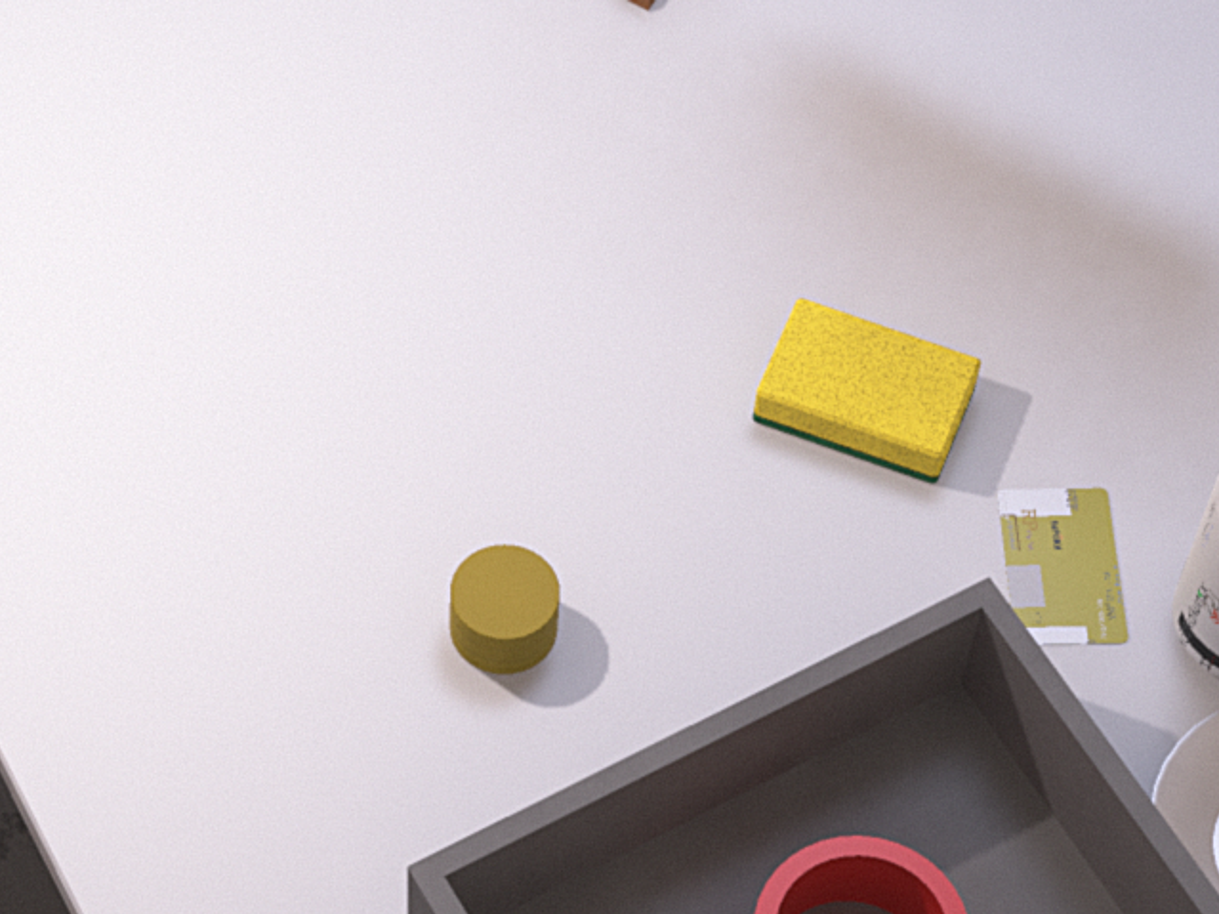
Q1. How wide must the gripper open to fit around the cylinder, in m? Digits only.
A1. 0.05

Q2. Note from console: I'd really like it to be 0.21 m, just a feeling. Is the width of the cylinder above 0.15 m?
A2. No.

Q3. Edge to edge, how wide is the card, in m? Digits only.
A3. 0.05

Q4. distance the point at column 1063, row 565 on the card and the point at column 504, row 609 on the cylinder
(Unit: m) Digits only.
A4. 0.27

